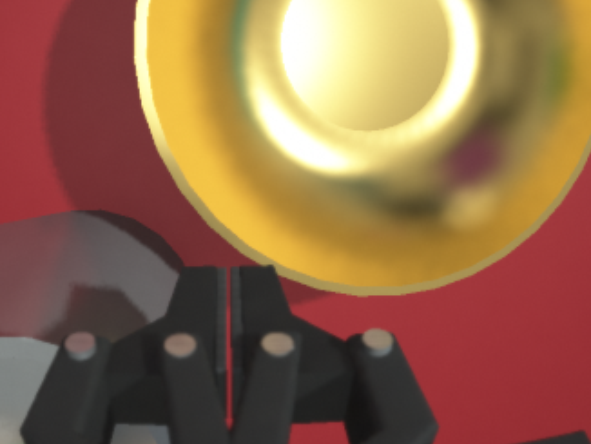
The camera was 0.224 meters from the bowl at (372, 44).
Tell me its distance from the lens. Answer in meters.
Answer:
0.224 meters
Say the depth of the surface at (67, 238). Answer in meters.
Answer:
0.202 meters
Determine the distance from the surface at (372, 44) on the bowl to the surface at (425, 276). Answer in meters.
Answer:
0.096 meters
